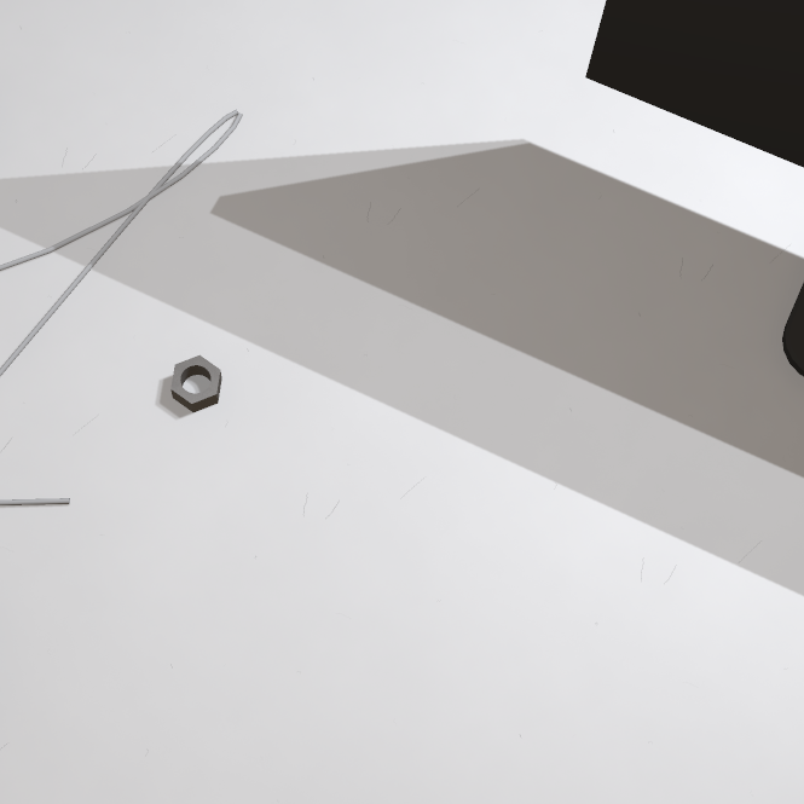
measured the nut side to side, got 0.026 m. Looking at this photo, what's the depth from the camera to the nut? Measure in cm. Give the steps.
True span ≈ 2.6 cm (given)
Edges: (172, 379), (218, 387)
Span in pixels = √((218 − 172)² + (387 − 379)²) = 47 px
Focal length ≈ 1610 px
Depth = focal length × true span / span in pixels = 1610 × 2.6 / 47 = 89.1 cm
